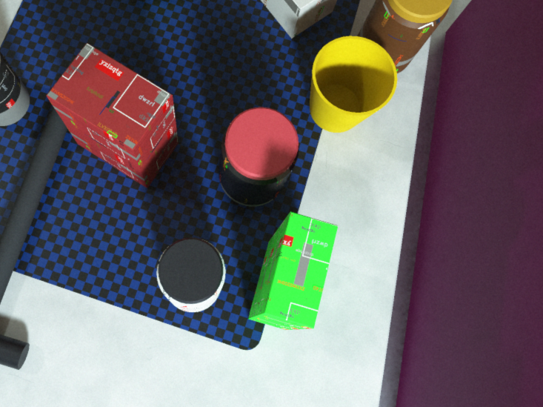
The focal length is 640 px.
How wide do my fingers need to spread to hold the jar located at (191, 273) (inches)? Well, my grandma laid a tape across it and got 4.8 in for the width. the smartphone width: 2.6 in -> 4.8 in
